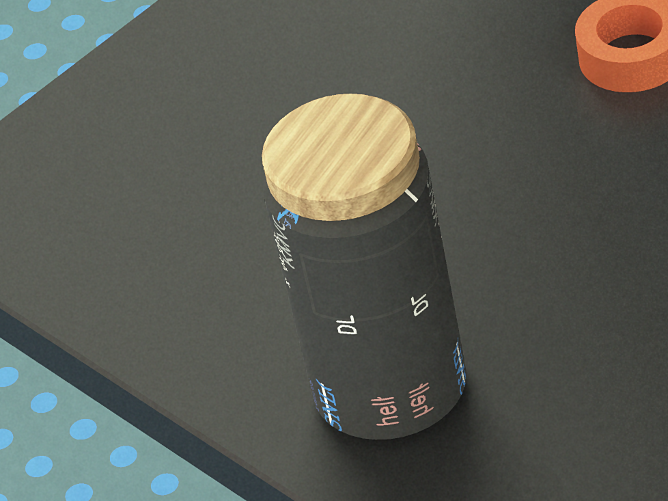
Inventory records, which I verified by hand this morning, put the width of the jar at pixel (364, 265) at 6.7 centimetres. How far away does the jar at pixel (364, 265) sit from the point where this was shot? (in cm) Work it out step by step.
True size ≈ 6.7 cm (your figure)
Opposite edges: (284, 281), (444, 251)
Size in pixels = √((444 − 284)² + (281 − 251)²) = 163 px
Focal length ≈ 2850 px
Distance = focal length × true size ÷ size in pixels = 2850 × 6.7 ÷ 163 = 117.1 cm
